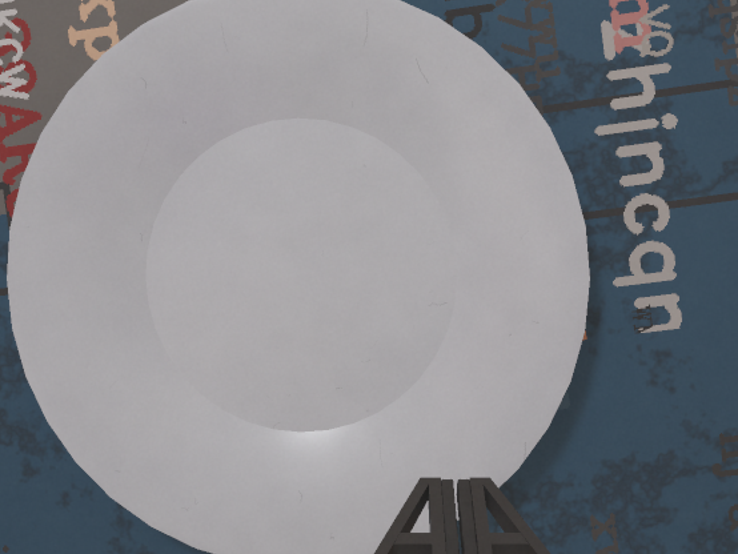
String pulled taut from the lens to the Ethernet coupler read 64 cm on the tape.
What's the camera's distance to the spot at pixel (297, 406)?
24.3 cm or so.

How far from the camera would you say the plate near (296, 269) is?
Around 24 cm.

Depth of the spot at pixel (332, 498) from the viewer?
Depth: 23.5 cm.

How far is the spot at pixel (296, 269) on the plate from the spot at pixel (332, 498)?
About 7.5 cm, straight-line.

